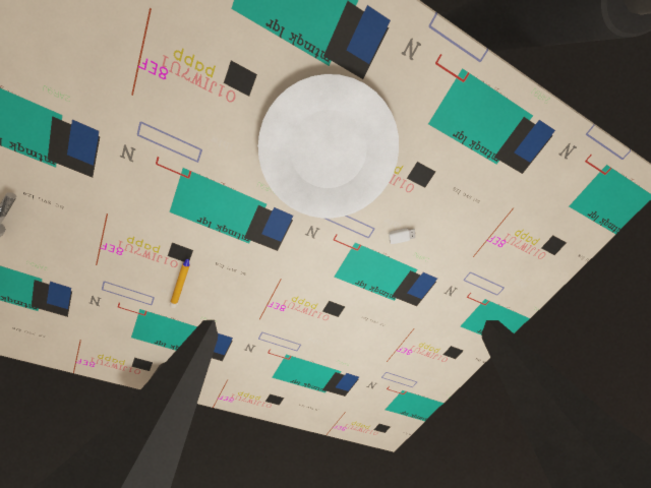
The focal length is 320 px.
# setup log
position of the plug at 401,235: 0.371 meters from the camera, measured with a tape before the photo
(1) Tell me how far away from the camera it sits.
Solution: 0.371 meters
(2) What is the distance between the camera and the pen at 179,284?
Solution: 0.386 meters
